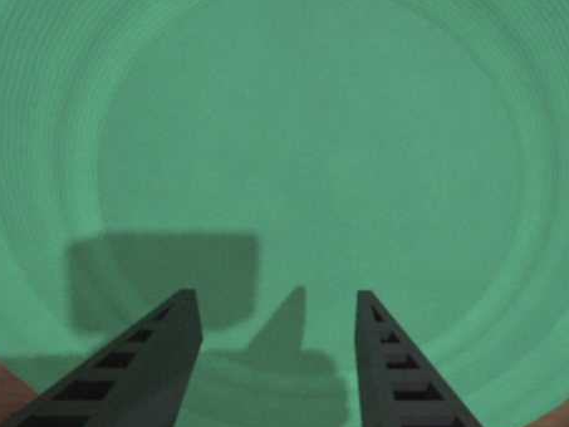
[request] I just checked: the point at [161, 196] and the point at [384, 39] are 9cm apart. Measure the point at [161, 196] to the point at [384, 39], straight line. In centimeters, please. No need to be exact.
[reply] 9
